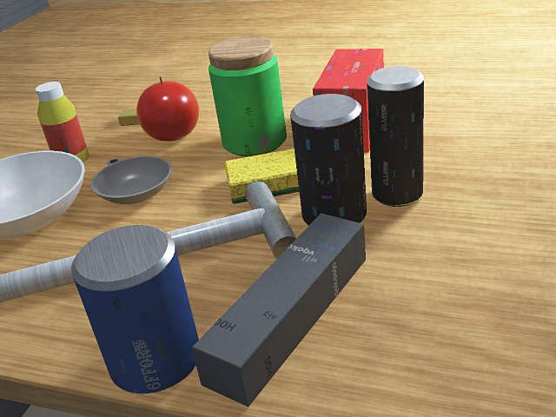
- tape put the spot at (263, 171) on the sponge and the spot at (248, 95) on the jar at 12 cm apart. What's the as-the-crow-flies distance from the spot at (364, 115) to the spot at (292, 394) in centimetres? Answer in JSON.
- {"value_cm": 45.3}
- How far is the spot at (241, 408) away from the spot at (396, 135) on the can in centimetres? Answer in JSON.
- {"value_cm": 35.9}
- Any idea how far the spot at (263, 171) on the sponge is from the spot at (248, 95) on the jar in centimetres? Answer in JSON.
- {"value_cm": 12}
